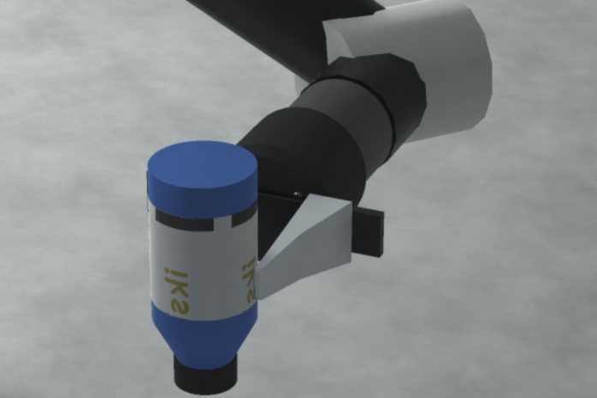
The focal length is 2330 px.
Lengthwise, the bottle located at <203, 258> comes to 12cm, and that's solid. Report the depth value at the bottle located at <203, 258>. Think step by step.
Actual size ≈ 12.0 cm (given)
Edge pixels: (202, 140), (202, 394)
Apparent size = 394 − 140 = 254 px
Distance = focal length × actual size / apparent size = 2330 × 12.0 / 254 = 110.1 cm
